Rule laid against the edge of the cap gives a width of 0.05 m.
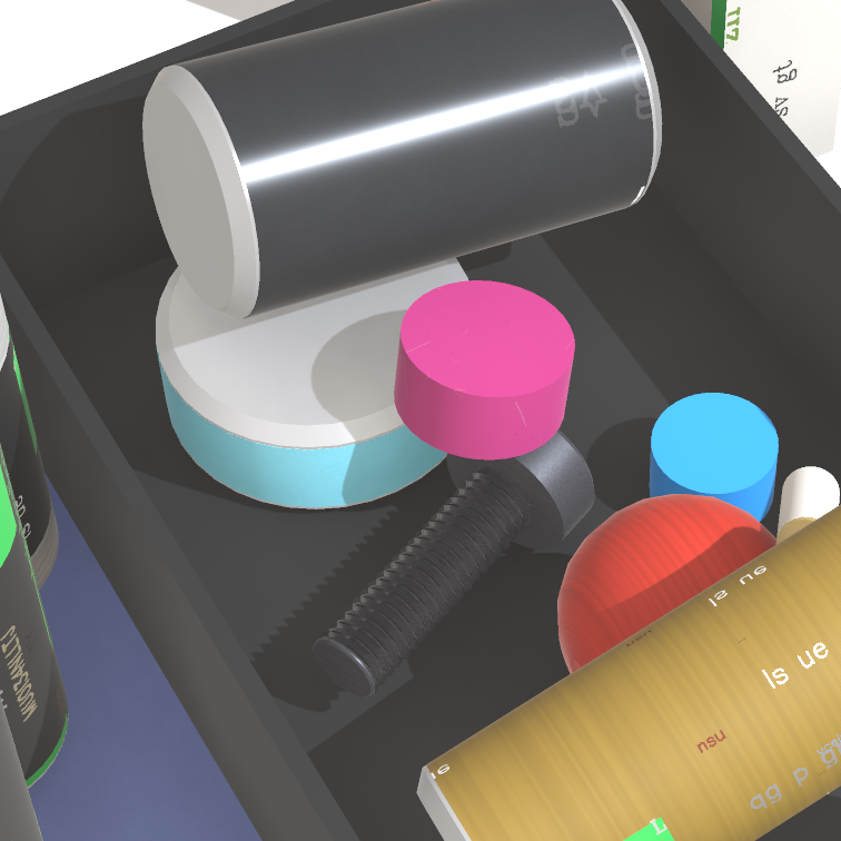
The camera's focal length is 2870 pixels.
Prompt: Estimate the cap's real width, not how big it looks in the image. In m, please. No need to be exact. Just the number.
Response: 0.05

